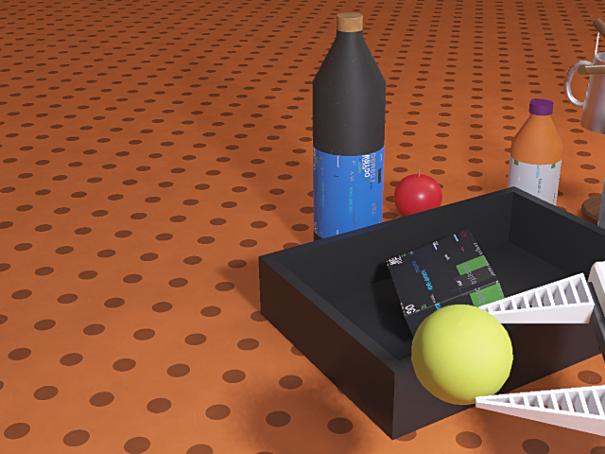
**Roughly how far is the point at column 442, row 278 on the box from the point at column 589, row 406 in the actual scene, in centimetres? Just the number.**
36.3

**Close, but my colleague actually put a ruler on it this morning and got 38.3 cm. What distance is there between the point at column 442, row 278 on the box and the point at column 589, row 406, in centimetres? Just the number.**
38.3

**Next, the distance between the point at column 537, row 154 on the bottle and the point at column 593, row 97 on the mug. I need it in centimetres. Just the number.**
21.1

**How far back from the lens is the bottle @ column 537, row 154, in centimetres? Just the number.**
115.3

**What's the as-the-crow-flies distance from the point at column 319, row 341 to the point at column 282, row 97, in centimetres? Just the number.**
101.2

